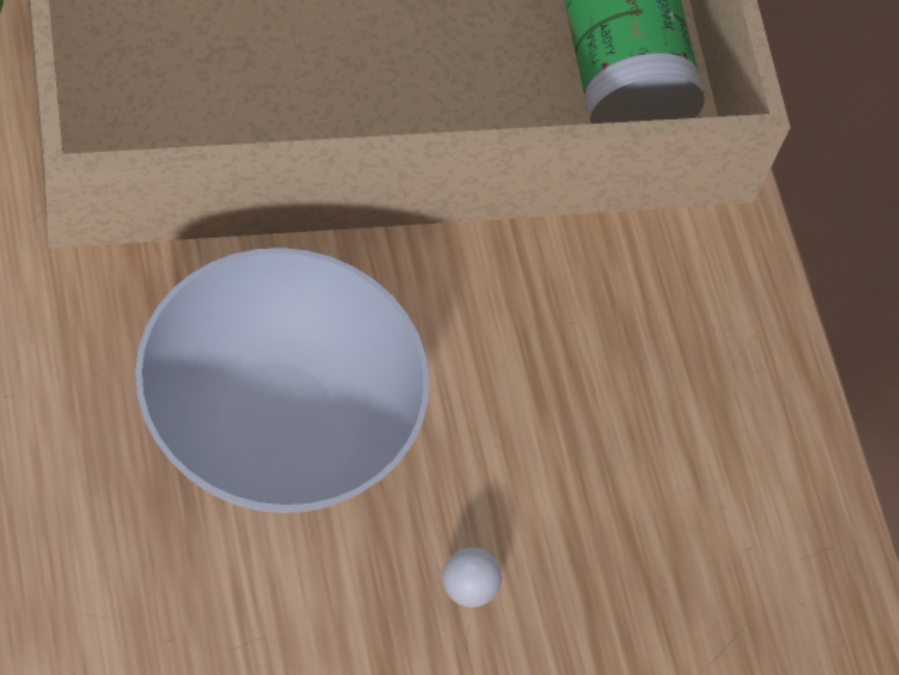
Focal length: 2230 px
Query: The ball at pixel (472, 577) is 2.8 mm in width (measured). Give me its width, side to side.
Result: That 2.8 mm doesn't fit this picture. I'd estimate 2.8 centimetres.
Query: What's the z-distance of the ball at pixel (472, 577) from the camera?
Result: 106.3 centimetres
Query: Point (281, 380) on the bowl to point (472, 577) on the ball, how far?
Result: 14.6 centimetres
